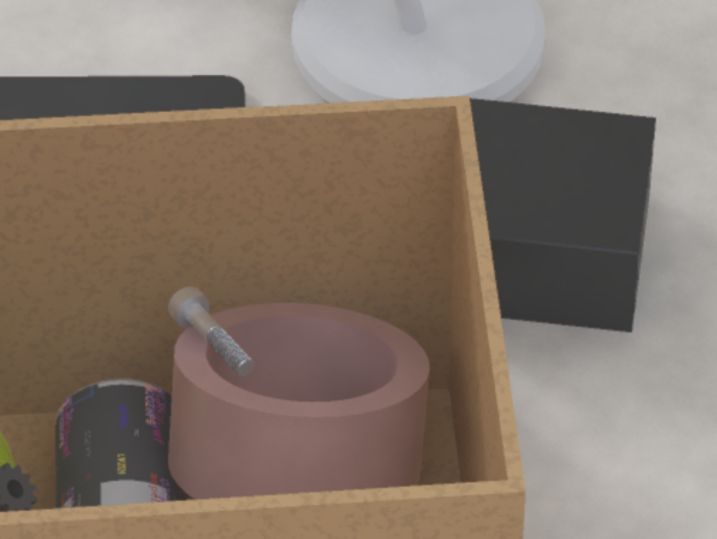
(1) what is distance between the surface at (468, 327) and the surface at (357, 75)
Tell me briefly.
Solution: About 26 cm.
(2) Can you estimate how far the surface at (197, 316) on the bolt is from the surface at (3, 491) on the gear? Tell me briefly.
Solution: roughly 11 cm
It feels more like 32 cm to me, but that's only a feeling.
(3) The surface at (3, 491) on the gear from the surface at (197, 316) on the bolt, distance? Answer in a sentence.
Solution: My estimate is 11 cm.
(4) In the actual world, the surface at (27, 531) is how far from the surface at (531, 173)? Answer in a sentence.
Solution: It comes to 36 cm.
